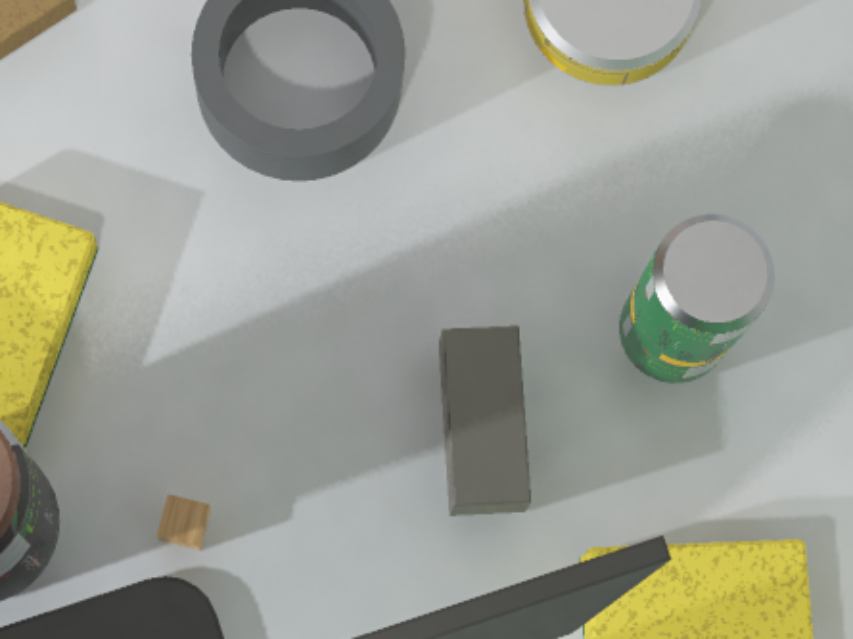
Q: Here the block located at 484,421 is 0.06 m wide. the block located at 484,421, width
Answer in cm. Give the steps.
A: Real span ≈ 6.0 cm (your figure)
Answer: 6.0 cm
